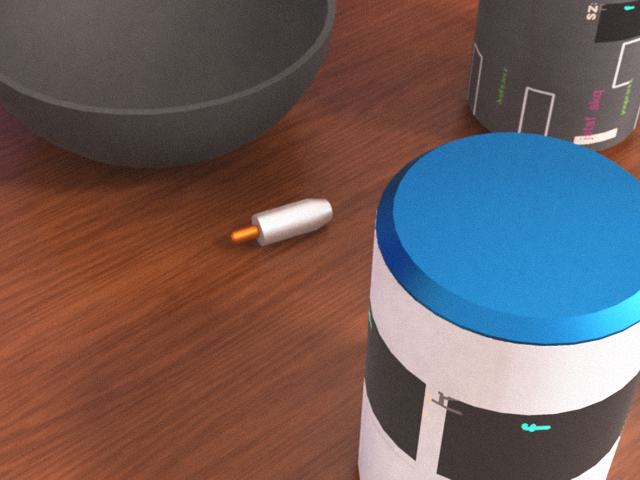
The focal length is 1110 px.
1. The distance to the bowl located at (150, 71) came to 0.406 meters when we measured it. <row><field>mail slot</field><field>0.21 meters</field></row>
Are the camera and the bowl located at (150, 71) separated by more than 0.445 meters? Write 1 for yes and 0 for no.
0
